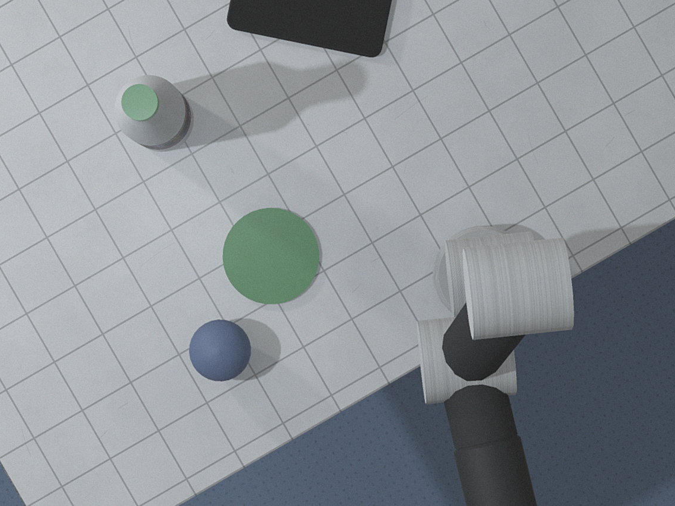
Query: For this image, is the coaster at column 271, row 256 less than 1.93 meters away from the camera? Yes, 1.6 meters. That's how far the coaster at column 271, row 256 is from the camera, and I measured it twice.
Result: yes
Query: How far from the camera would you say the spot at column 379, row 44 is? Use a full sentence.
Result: The z-distance from the camera to the spot at column 379, row 44 is 1.6 meters.
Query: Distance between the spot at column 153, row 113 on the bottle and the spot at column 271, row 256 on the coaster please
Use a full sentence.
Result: A string stretched from the spot at column 153, row 113 on the bottle to the spot at column 271, row 256 on the coaster would measure 0.21 meters.
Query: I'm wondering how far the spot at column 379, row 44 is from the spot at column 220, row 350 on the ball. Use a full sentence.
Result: A string stretched from the spot at column 220, row 350 on the ball to the spot at column 379, row 44 would measure 0.25 meters.
